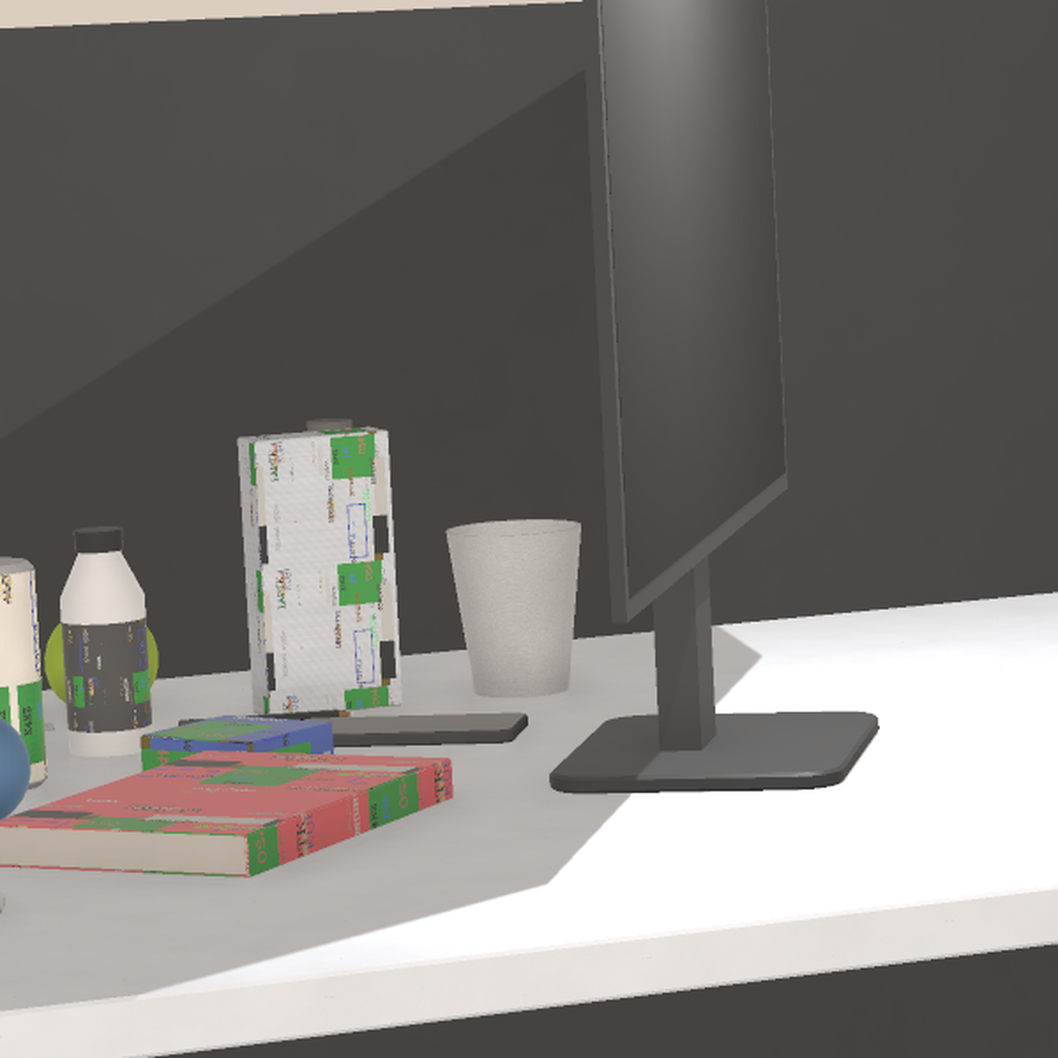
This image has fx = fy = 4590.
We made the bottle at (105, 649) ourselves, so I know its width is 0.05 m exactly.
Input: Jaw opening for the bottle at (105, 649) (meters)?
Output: 0.05
